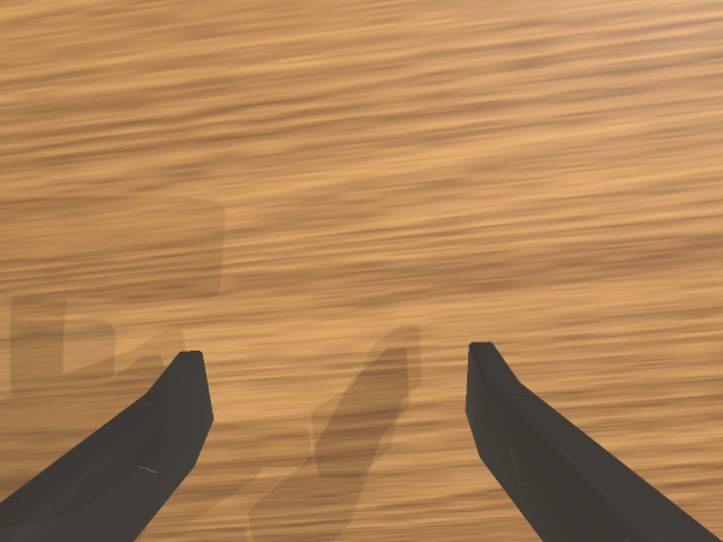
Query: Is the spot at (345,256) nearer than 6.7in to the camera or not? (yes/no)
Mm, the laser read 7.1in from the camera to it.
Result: no
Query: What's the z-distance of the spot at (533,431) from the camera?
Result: It's 4.5in away.
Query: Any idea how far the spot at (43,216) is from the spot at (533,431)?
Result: 6.7in
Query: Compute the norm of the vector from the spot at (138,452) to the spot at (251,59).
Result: 4.6in
